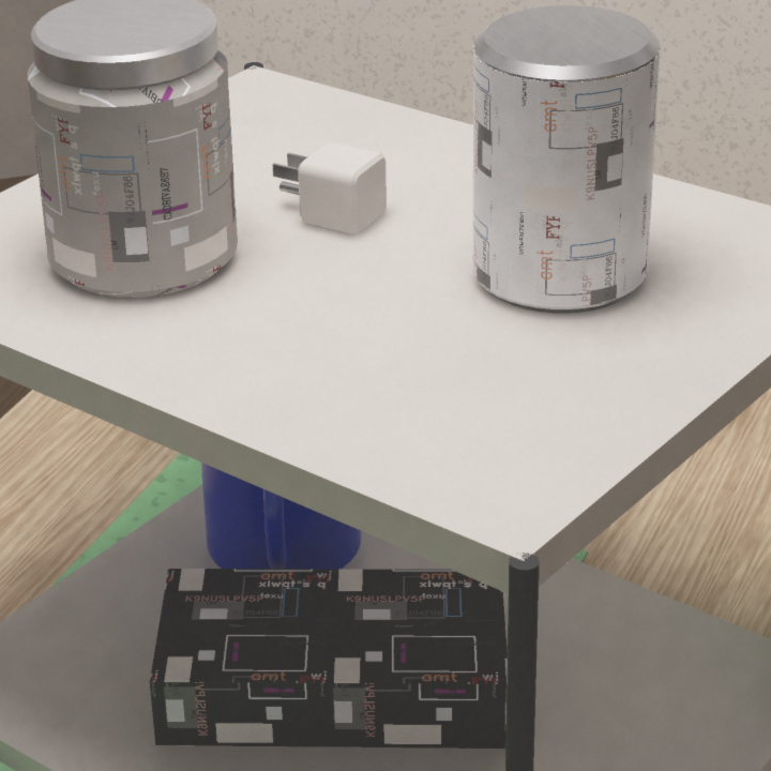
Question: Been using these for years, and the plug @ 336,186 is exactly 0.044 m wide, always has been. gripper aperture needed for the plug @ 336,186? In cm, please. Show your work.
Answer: True span ≈ 4.4 cm (as stated)
There's nothing to calculate: the width is 4.4 cm.
